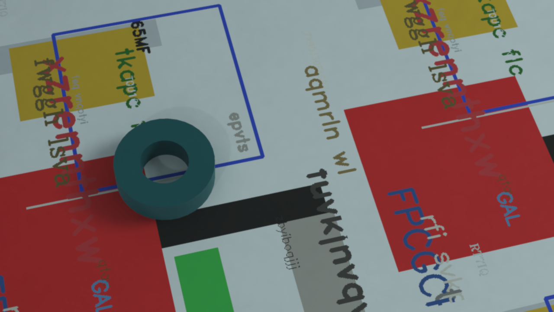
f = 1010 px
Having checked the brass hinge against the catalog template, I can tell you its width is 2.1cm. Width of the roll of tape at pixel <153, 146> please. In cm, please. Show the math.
Distance from the camera ≈ 65.8 cm
Edge pixels: (114, 169), (214, 169)
Apparent size = 214 − 114 = 100 px
Real size = distance from the camera × apparent size ÷ focal length = 65.8 × 100 ÷ 1010 = 6.5 cm
